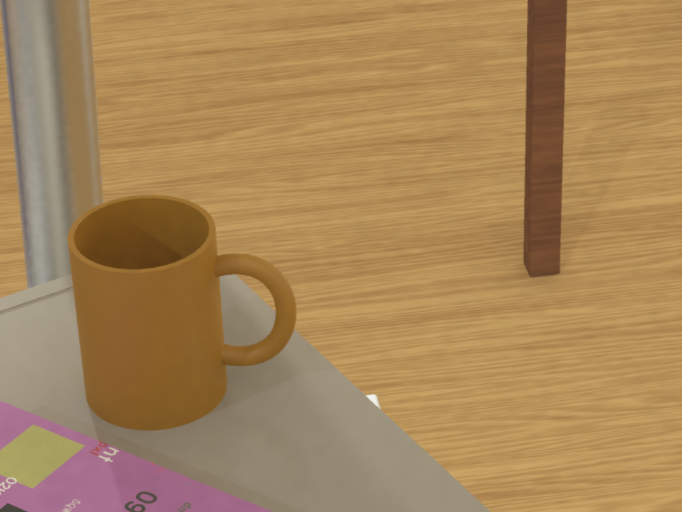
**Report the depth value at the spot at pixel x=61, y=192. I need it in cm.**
129.5

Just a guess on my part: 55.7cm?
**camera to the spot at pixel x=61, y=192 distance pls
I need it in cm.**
129.5

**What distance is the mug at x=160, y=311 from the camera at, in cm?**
99.5

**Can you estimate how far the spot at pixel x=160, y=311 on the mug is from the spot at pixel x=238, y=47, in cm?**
345.6

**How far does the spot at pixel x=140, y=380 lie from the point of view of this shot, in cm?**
101.4

